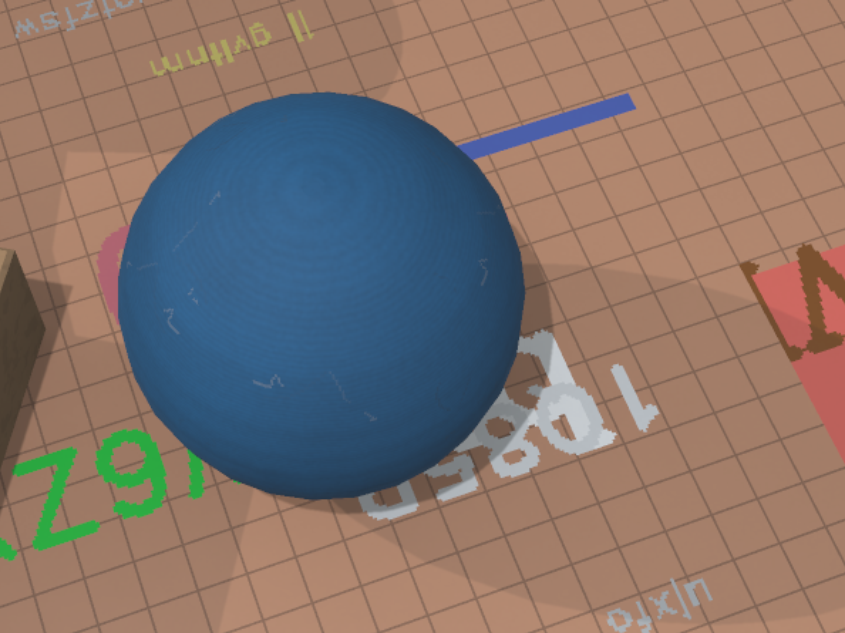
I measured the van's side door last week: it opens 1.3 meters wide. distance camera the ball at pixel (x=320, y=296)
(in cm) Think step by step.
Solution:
True size ≈ 5.8 cm
Edges: (170, 160), (472, 432)
Size in the image = sqrt((472 - 170)^2 + (432 - 160)^2) = 406 px
Focal length ≈ 1690 px
Depth = focal length * true size / size in the image = 1690 * 5.8 / 406 = 24.1 cm
